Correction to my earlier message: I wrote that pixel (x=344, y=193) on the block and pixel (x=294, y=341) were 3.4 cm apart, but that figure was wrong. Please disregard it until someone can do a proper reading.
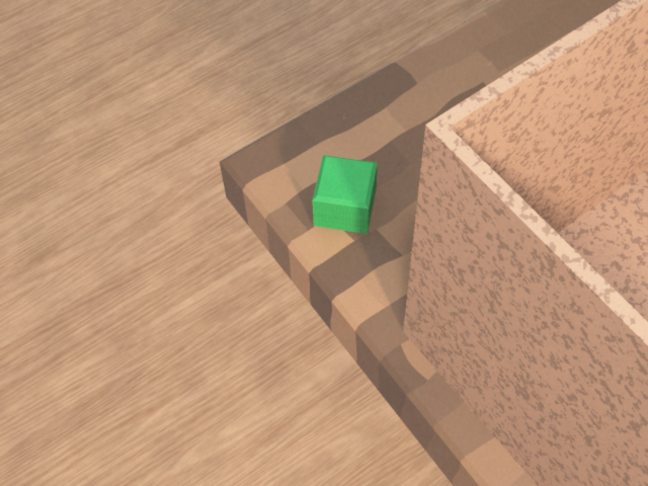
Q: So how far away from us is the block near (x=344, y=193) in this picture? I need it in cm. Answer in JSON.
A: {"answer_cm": 35.9}
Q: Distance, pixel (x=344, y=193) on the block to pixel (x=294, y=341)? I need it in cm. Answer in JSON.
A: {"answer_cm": 95.3}
